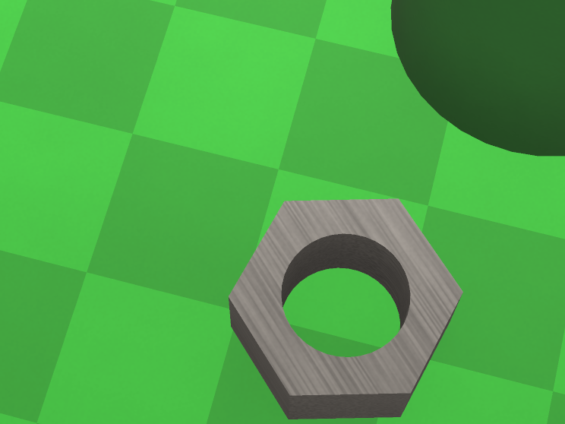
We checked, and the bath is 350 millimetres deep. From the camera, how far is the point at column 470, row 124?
I'd estimate 285 millimetres.
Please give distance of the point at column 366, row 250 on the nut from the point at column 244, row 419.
About 41 millimetres.
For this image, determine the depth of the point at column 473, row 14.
The depth is 249 millimetres.
